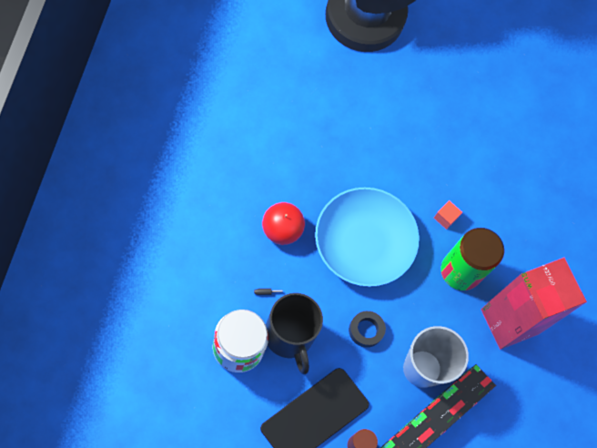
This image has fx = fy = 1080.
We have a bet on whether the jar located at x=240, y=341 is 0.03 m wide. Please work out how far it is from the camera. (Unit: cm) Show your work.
Physical span ≈ 7.8 cm
Edges: (215, 328), (263, 353)
Apparent span = √((263 − 215)² + (353 − 328)²) = 54 px
Distance from the camera = focal length × physical span ÷ apparent span = 1080 × 7.8 ÷ 54 = 156.0 cm
